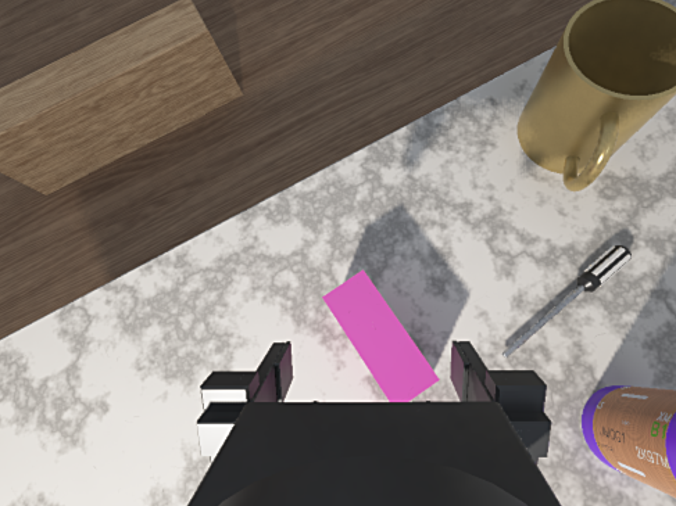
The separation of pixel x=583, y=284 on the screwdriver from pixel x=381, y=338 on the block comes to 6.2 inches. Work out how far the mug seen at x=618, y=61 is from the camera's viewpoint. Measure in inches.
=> That's 10.6 inches.
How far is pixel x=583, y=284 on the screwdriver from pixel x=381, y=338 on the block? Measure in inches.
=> It comes to 6.2 inches.
